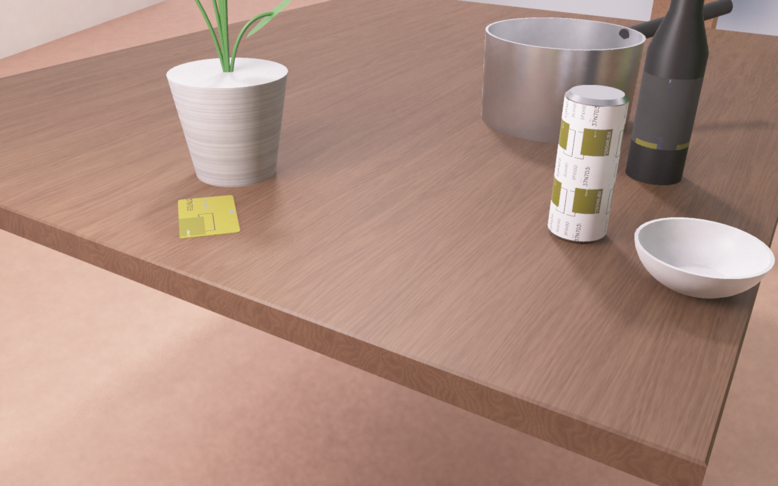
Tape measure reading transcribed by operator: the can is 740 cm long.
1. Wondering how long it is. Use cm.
I think there's been a mix-up: it looks like 13.8 cm, not 740 cm.
